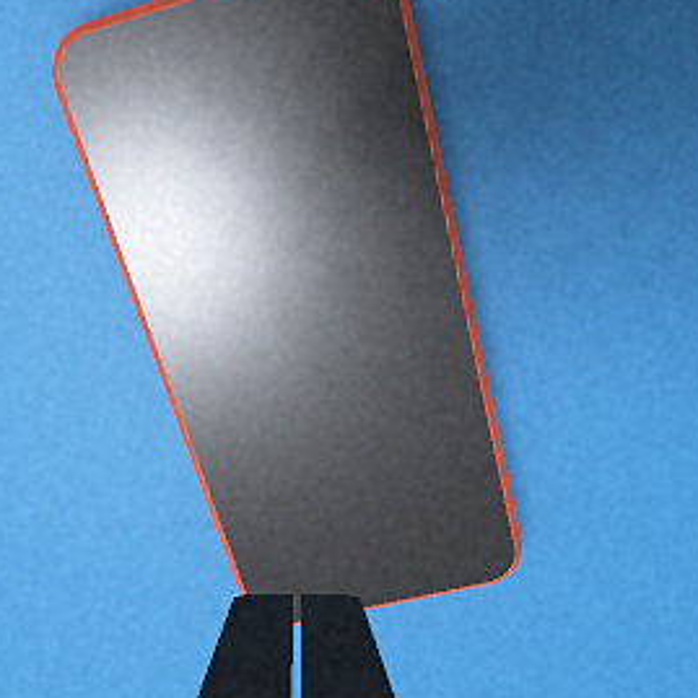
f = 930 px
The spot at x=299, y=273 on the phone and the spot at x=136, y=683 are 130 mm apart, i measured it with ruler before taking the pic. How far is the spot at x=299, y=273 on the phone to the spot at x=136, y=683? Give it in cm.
13 centimetres
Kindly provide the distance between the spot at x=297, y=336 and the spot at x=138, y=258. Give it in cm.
3.8 centimetres
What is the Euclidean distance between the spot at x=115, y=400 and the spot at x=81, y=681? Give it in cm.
8.8 centimetres
